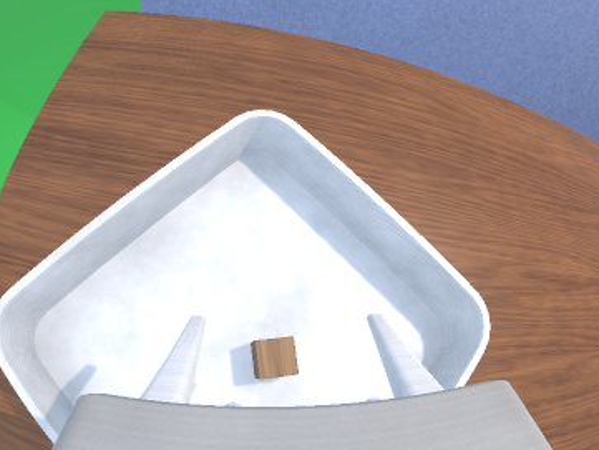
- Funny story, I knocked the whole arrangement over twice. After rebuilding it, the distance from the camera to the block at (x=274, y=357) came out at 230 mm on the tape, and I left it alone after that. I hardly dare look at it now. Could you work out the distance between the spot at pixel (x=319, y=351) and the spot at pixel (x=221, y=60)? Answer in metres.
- I get 0.314 m.
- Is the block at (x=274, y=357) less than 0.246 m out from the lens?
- yes
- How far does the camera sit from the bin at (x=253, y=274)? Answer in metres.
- Depth: 0.277 m.
